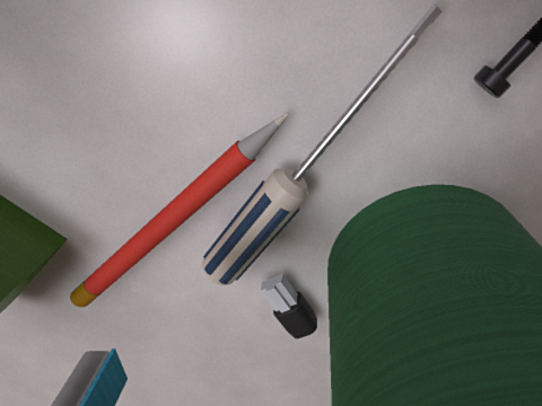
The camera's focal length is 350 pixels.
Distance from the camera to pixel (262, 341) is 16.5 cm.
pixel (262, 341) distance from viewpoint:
16.5 cm.
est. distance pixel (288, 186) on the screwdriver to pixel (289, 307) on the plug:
5.5 cm.
